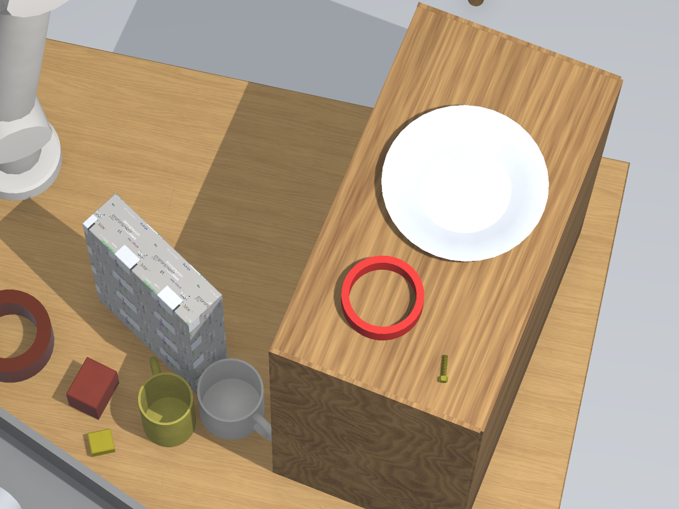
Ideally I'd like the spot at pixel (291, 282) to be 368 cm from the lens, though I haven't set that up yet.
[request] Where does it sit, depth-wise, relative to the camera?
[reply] 365 cm.
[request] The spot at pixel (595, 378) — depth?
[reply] 448 cm.
